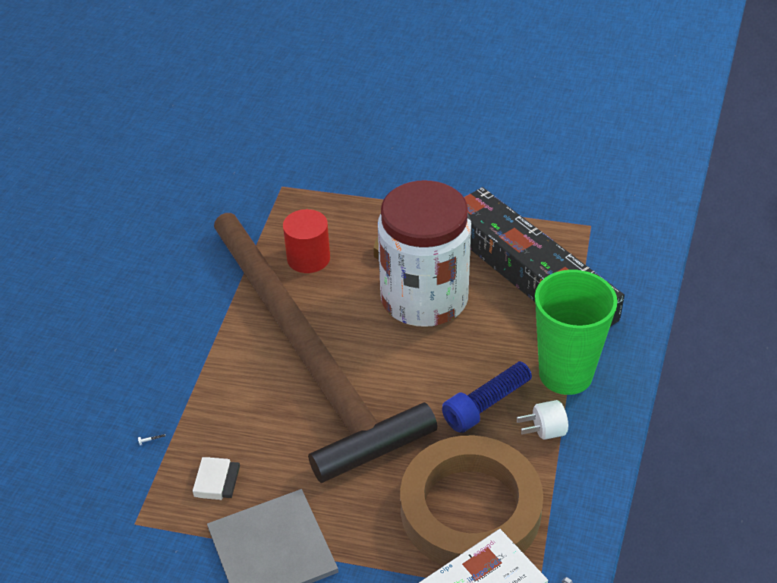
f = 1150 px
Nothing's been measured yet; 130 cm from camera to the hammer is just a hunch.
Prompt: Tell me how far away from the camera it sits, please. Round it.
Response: Approximately 101 cm.

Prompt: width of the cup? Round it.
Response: Approximately 6 cm.

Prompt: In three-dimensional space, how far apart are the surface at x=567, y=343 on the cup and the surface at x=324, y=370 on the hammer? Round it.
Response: Approximately 22 cm.

